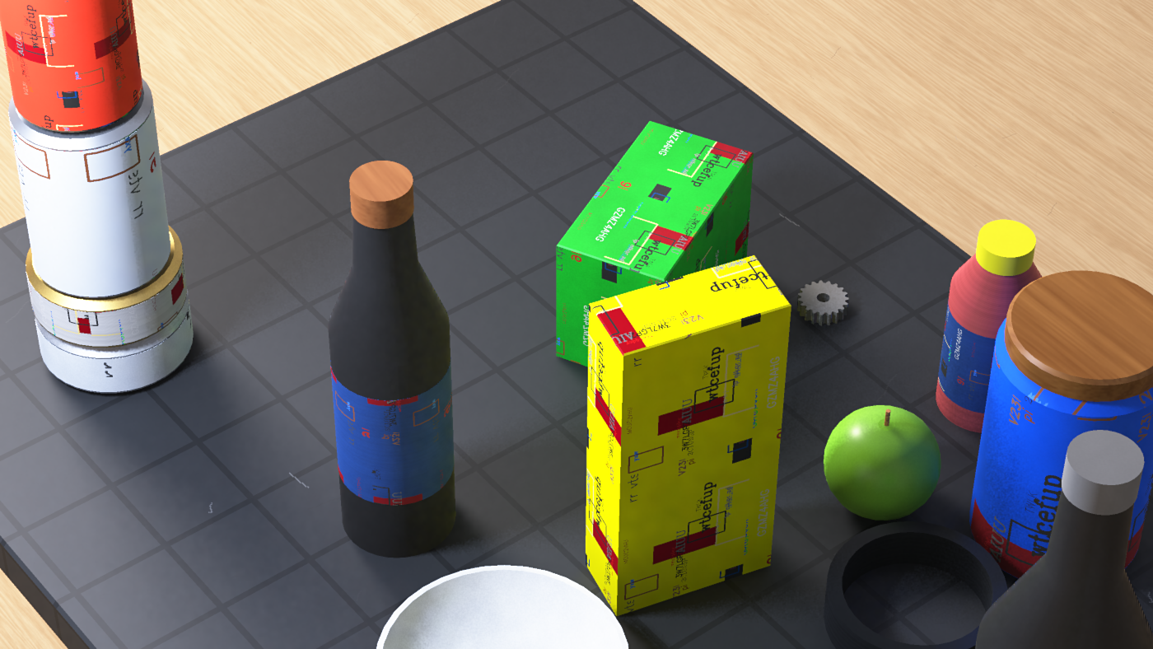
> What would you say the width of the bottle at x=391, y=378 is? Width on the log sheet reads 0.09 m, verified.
0.09 m
